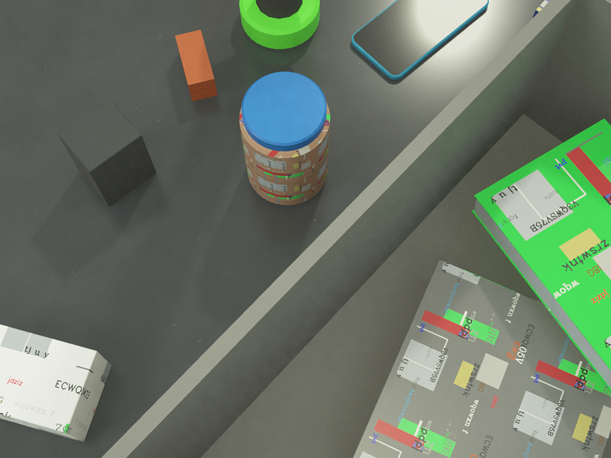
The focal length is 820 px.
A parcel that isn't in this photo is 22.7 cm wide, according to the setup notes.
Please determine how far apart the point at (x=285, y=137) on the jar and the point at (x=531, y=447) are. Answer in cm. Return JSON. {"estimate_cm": 35.3}
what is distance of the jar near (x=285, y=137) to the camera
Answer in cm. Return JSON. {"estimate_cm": 75.1}
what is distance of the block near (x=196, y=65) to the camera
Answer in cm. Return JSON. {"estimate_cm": 89.9}
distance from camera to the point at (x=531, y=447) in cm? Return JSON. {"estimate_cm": 72}
